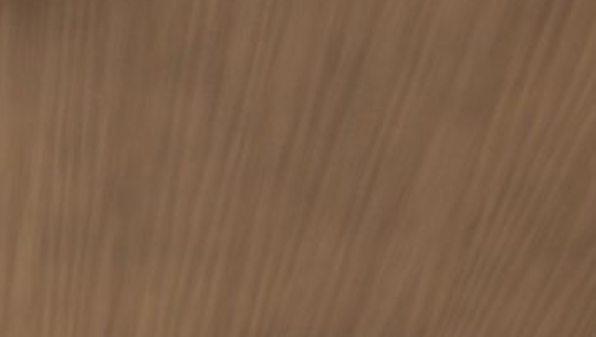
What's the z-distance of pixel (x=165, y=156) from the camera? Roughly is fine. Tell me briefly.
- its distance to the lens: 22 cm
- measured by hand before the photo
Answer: 22 cm, as you mentioned.
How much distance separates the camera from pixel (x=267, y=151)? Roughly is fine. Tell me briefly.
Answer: It's 23 cm away.
